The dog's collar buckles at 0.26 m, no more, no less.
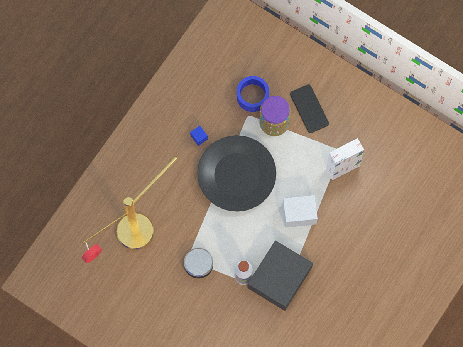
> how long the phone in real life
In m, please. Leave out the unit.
0.14
